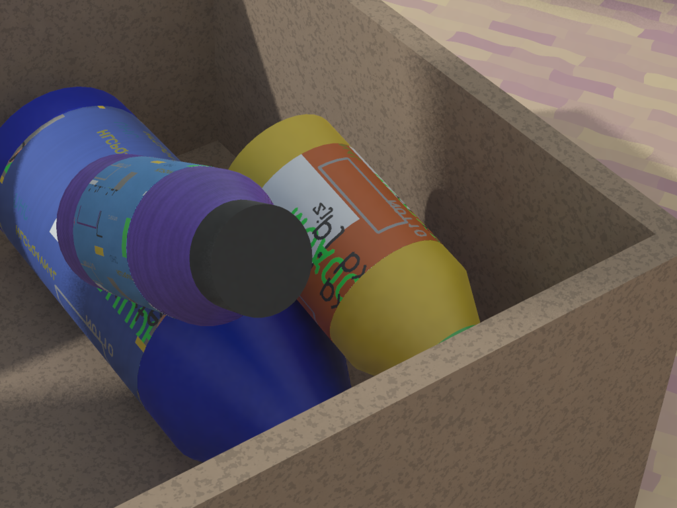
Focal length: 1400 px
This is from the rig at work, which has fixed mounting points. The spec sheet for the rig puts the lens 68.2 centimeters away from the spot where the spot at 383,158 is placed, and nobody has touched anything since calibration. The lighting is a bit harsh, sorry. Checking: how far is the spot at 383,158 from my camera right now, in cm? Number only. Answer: 68.2
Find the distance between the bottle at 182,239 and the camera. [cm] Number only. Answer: 50.2
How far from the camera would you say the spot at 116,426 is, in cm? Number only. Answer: 66.3
